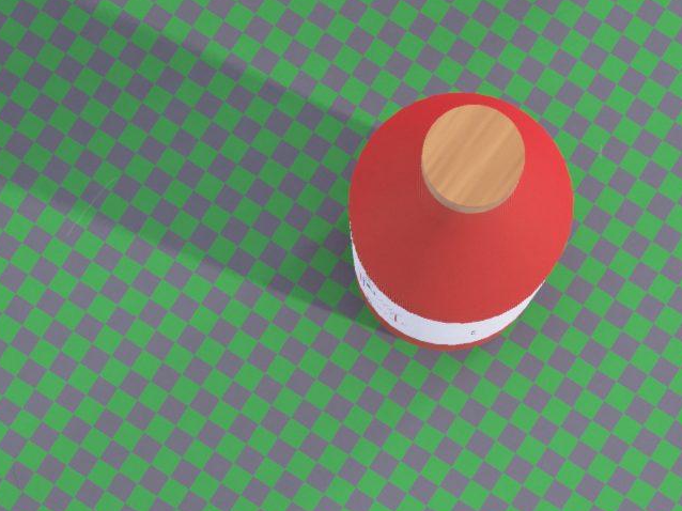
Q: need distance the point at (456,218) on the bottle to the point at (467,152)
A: 39 millimeters
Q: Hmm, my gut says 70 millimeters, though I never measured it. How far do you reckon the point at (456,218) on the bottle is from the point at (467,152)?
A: 39 millimeters
